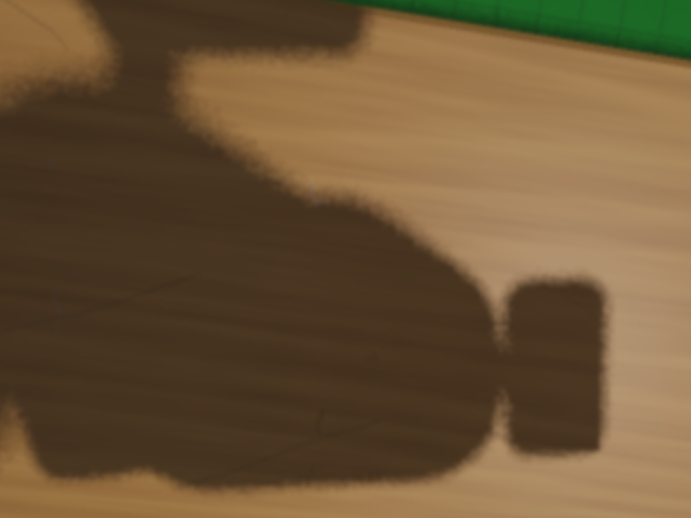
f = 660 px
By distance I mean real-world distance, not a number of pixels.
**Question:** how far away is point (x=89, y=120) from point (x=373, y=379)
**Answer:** As the crow flies, point (x=373, y=379) to point (x=89, y=120) is 89 millimetres.

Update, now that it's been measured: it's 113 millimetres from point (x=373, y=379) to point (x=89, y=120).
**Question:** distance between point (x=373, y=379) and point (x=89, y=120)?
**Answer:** The direct distance between point (x=373, y=379) and point (x=89, y=120) works out to 113 millimetres.

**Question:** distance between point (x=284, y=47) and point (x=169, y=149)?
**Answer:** Measured in 3D, the distance from point (x=284, y=47) to point (x=169, y=149) is 46 millimetres.

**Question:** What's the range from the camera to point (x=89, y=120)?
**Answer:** Point (x=89, y=120) sits 219 millimetres from the camera.

